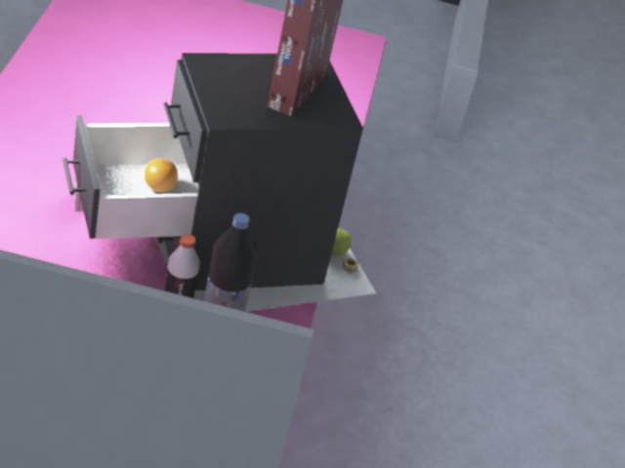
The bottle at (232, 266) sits 8.6 feet from the camera.
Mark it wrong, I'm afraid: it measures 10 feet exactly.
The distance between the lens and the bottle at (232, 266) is 10 feet.
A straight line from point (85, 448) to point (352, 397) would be 5.5 feet long.
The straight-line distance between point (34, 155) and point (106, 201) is 2.1 feet.
